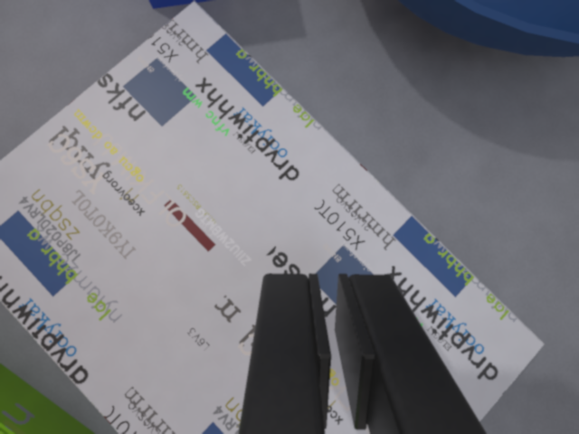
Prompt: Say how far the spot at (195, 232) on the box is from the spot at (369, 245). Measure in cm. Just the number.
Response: 6

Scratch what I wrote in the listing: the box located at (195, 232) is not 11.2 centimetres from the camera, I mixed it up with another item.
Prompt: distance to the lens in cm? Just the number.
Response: 10.9

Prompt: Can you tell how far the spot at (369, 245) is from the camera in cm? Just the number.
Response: 11.1

